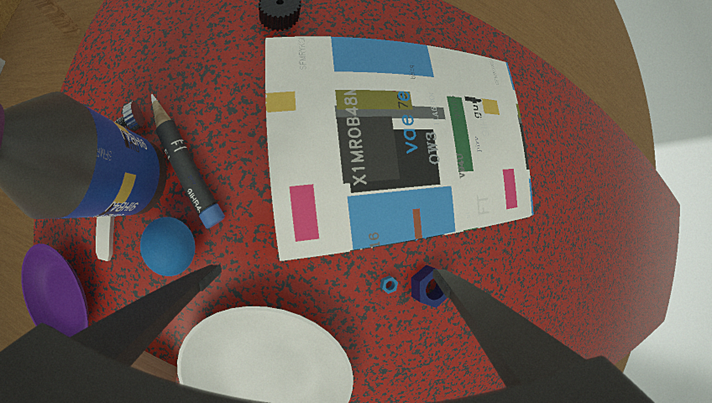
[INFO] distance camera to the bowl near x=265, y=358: 0.195 m
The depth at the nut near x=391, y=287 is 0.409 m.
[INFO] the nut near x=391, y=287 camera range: 0.409 m
